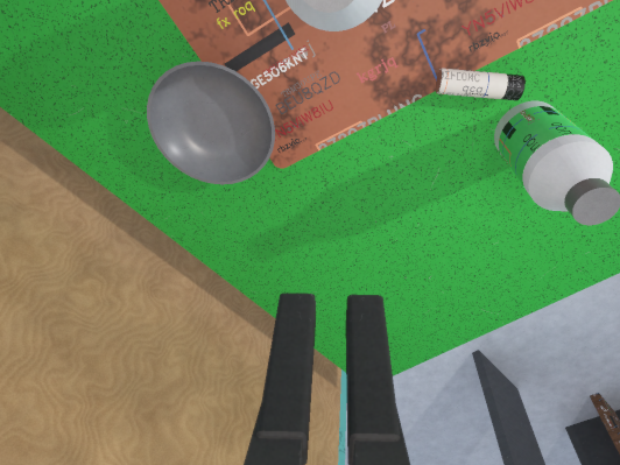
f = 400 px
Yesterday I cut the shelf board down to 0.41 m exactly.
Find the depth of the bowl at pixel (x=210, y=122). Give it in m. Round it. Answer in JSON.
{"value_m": 0.39}
